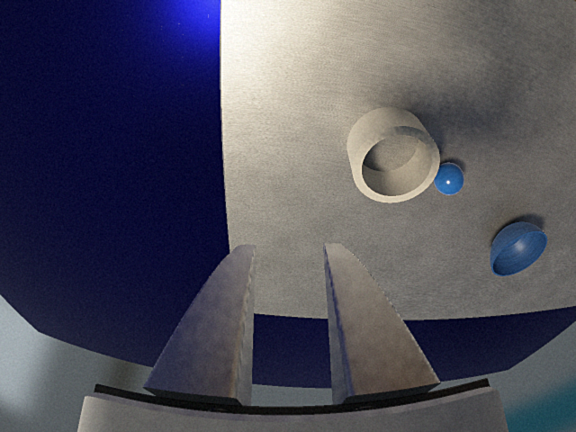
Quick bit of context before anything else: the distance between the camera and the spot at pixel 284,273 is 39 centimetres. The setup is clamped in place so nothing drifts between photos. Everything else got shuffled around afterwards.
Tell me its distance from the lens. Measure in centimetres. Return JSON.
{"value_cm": 39}
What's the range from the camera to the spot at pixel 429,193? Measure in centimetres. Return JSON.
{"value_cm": 28.8}
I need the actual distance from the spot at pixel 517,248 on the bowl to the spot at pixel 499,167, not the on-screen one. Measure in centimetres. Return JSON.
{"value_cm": 15.4}
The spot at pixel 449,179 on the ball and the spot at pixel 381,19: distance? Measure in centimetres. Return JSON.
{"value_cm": 15}
